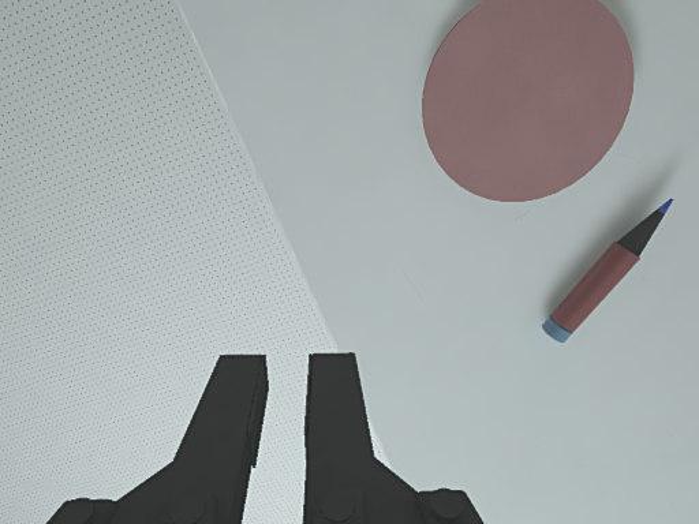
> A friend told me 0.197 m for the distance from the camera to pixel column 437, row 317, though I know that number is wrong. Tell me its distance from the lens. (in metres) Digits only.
0.261
